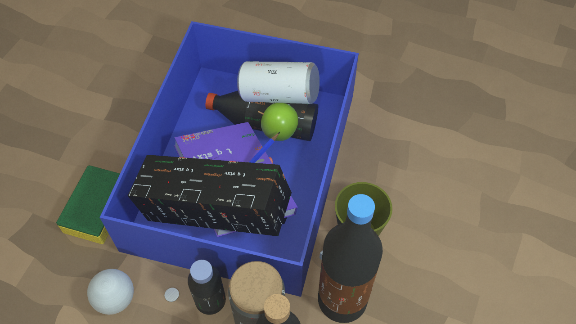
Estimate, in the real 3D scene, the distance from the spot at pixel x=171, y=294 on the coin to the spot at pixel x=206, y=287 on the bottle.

Approximately 0.116 m.

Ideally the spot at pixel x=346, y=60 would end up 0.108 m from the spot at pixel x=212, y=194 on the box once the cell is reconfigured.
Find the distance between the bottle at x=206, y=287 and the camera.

Approximately 0.874 m.

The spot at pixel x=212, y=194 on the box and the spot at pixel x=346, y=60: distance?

Approximately 0.373 m.

